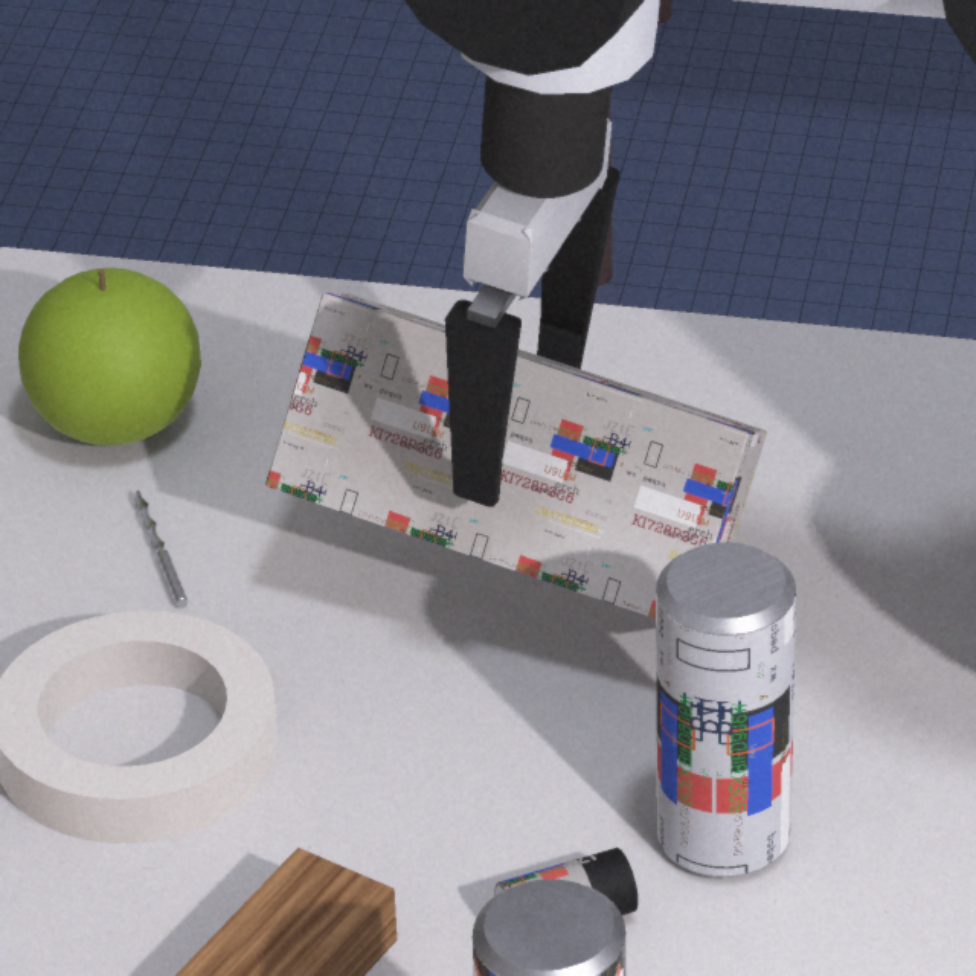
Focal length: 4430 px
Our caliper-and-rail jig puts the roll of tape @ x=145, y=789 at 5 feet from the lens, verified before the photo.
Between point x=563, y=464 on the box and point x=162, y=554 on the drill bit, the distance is 0.6 feet.
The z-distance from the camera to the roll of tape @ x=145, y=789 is 5 feet.
